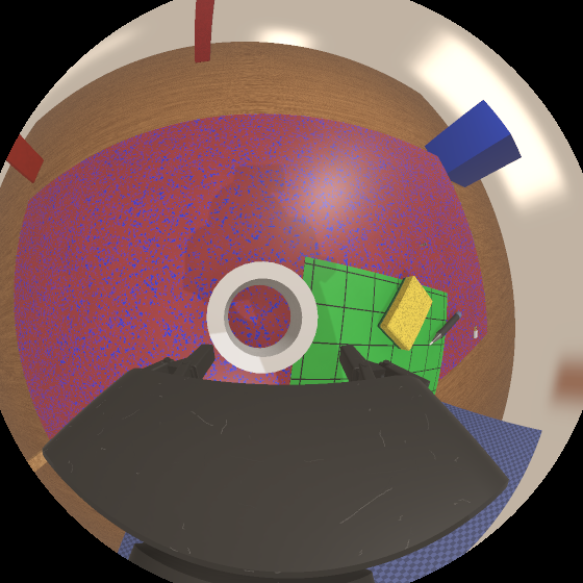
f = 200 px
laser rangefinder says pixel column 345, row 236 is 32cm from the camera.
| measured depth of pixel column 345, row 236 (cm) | 32 |
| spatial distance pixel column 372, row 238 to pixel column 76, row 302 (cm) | 56 |
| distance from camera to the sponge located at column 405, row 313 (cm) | 30 |
